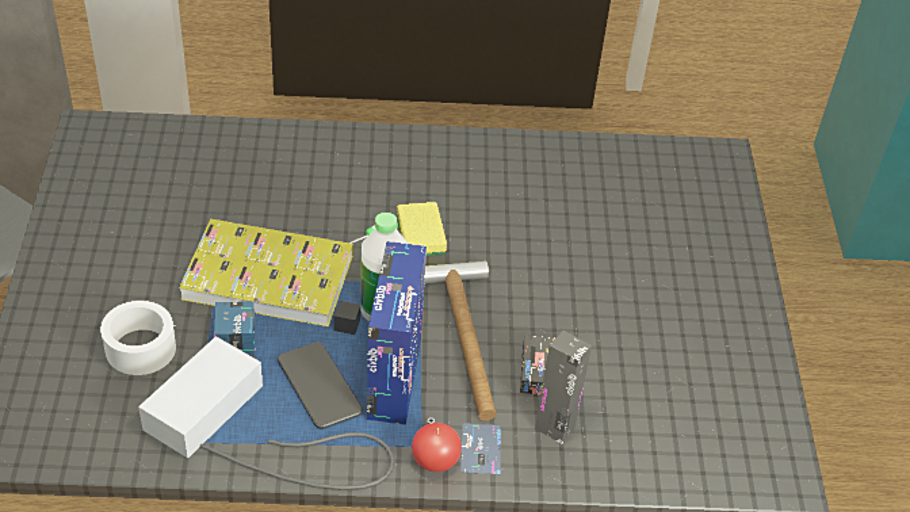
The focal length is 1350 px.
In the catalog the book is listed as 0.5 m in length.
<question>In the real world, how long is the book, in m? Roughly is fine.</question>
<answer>0.5 m</answer>
